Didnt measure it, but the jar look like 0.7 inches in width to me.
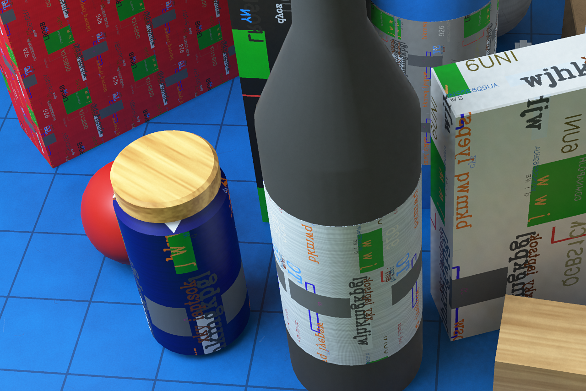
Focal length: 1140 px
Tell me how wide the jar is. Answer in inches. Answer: 2.3 inches
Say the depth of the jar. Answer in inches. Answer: 23 inches
